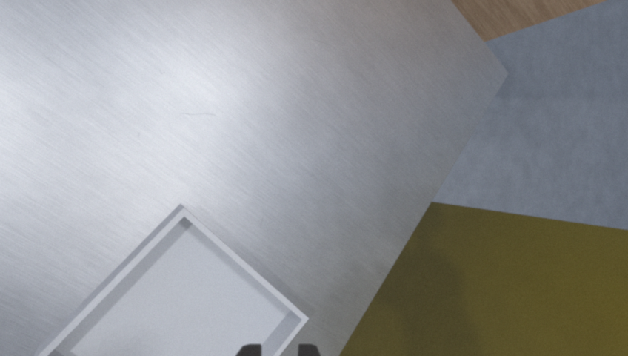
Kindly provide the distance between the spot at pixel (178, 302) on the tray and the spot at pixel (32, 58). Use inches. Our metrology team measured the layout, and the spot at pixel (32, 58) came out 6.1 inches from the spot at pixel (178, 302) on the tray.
6.1 inches.
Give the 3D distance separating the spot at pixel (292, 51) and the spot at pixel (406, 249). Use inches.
Roughly 21.6 inches.
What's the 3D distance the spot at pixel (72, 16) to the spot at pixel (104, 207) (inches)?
Roughly 4.1 inches.
